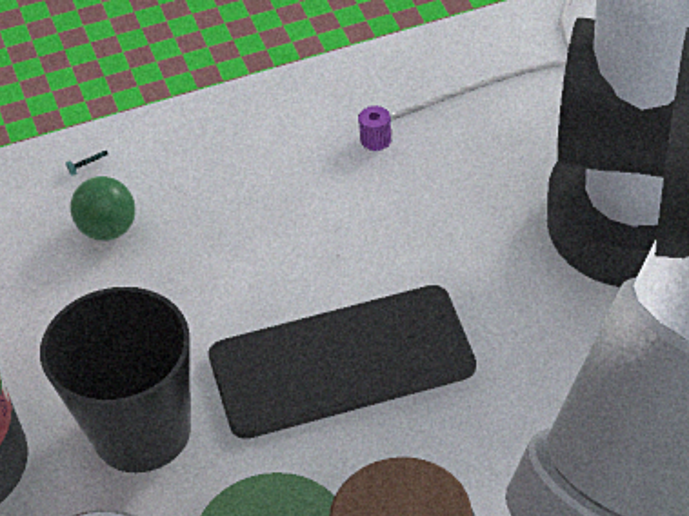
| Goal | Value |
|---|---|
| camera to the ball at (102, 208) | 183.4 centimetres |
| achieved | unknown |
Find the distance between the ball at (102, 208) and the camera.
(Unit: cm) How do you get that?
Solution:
Actual size: about 3.8 cm
Edges: (71, 208), (135, 208)
Size in the image = 135 - 71 = 64 px
Focal length: about 1690 px
Distance from the camera = focal length * actual size / size in the image = 1690 * 3.8 / 64 = 100.3 cm
